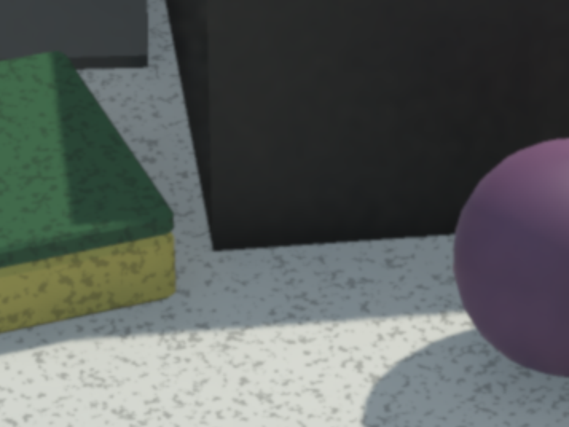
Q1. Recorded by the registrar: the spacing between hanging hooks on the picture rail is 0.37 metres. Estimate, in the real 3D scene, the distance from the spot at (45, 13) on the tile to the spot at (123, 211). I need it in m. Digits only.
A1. 0.149

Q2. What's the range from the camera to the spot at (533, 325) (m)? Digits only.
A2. 0.849

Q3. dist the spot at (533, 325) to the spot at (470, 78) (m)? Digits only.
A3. 0.087

